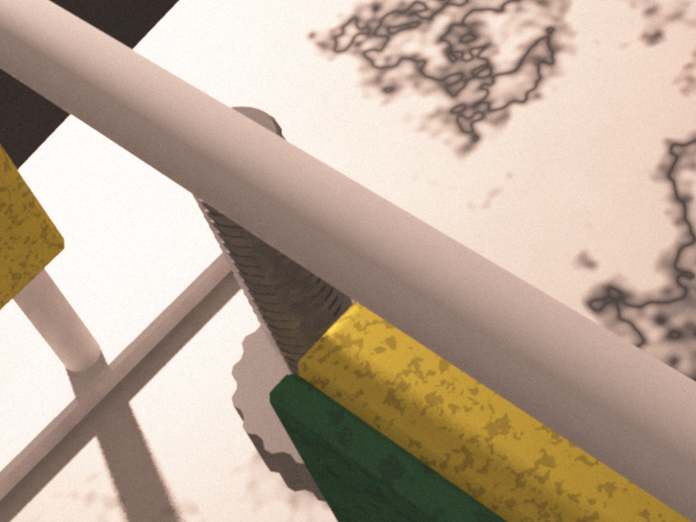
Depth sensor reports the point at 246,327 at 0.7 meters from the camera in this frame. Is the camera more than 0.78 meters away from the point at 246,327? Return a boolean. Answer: false
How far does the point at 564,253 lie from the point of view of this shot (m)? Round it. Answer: 0.68 meters
